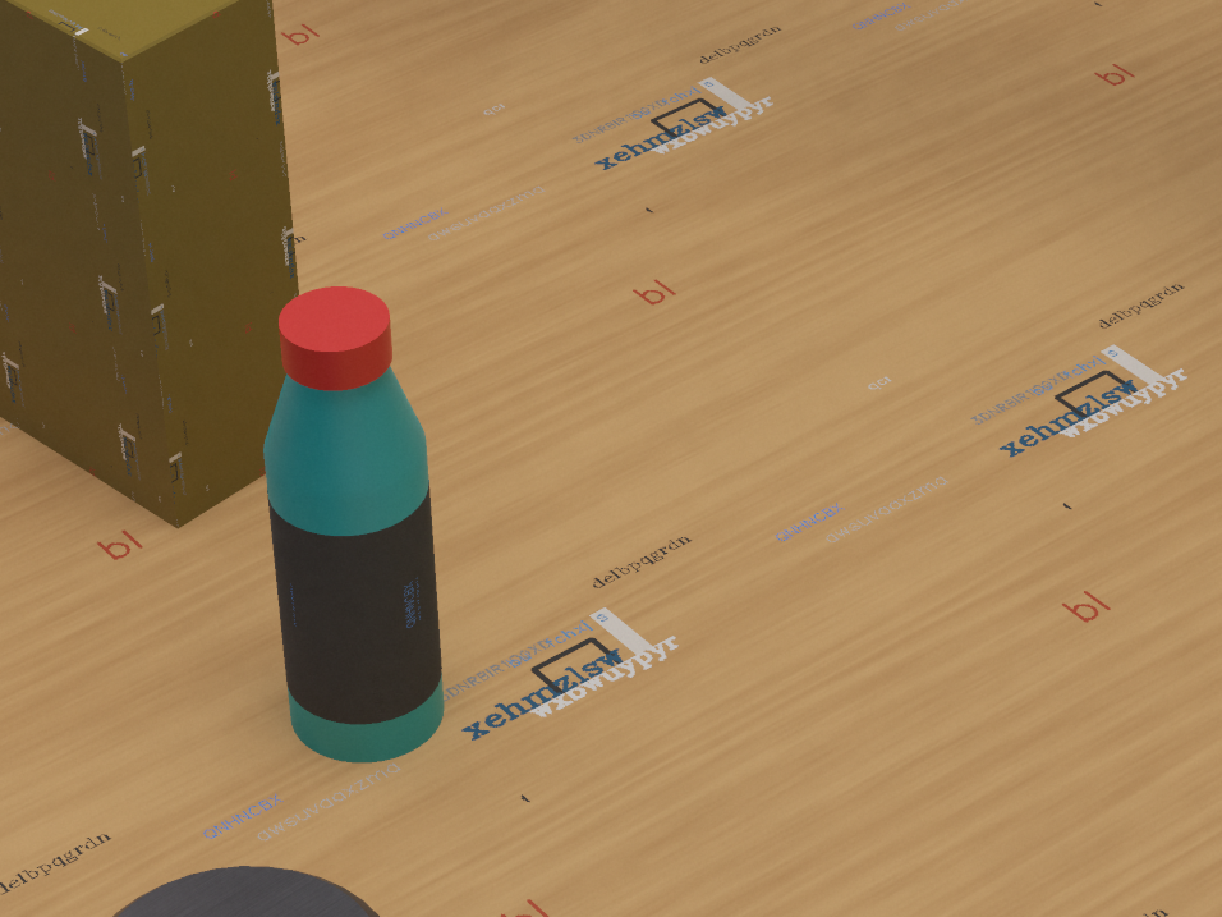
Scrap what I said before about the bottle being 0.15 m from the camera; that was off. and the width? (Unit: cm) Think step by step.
Distance ≈ 108.3 cm
Edge pixels: (272, 531), (431, 517)
Size in pixels = sqrt((431 - 272)^2 + (531 - 517)^2) = 160 px
Focal length ≈ 3910 px
Real size = distance * size in pixels / focal length = 108.3 * 160 / 3910 = 4.4 cm
